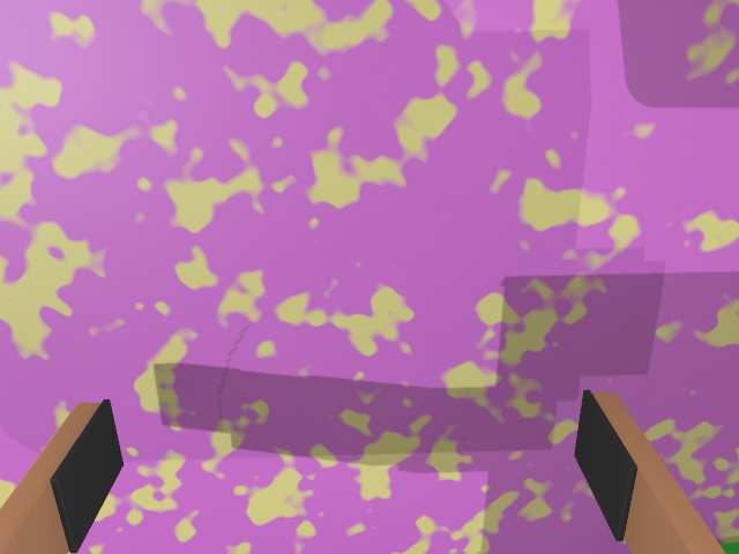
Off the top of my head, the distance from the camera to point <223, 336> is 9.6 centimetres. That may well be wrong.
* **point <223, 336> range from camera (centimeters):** 9.3
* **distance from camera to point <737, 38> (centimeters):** 7.9
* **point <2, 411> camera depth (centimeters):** 9.7
